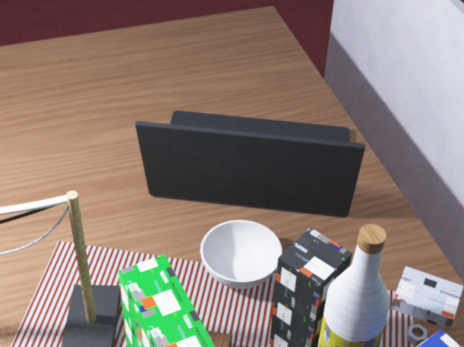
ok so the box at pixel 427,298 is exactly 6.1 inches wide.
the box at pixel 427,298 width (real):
6.1 inches.
